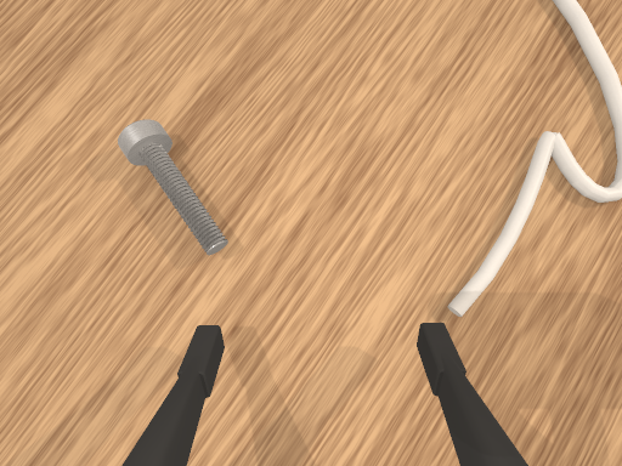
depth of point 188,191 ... 0.14 m.
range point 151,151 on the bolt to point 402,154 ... 0.11 m.
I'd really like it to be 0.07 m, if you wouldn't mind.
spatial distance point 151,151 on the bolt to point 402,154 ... 0.11 m.
